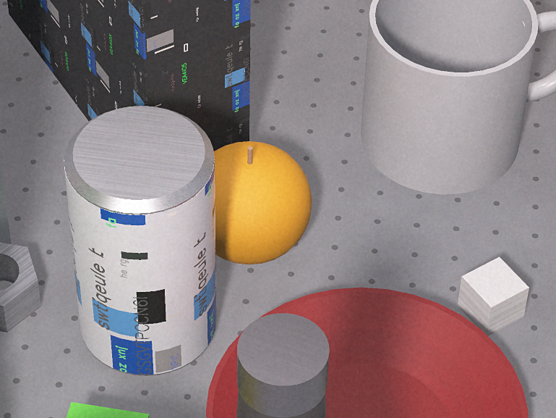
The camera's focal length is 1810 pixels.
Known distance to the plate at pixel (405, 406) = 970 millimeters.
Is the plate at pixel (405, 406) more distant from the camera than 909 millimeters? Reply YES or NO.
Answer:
YES
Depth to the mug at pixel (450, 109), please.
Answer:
1031 millimeters
